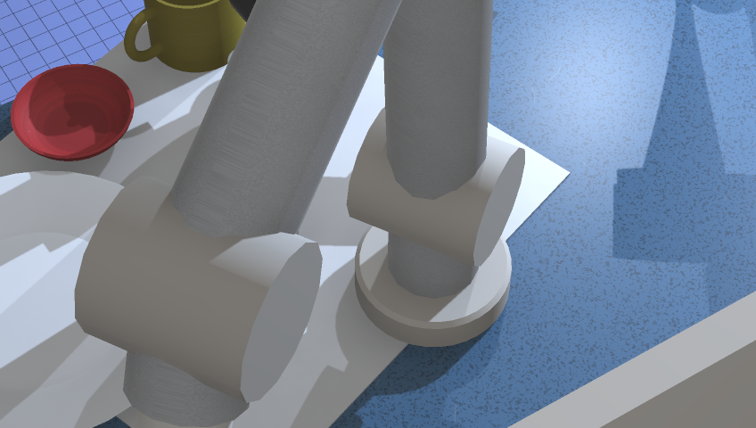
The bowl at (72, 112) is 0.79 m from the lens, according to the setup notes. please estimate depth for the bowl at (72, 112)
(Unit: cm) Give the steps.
Distance from the camera ~ 79.0 cm (as stated)
There's nothing to calculate: the depth is 79.0 cm.
